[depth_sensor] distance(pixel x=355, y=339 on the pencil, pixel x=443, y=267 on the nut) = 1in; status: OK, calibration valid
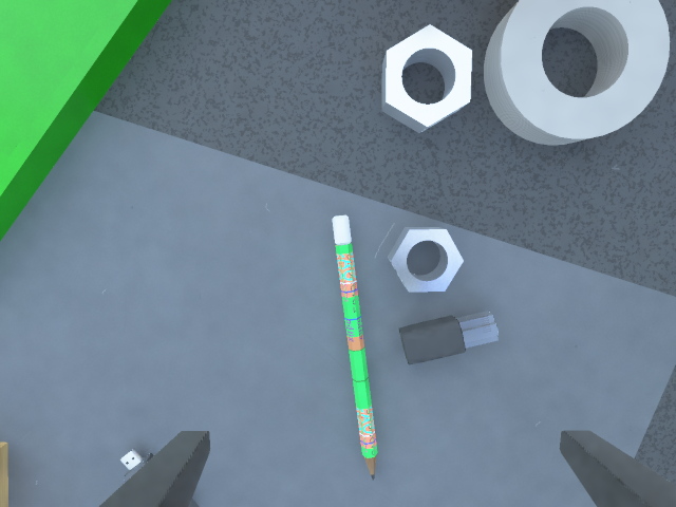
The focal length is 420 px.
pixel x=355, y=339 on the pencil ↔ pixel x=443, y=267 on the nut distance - 1in
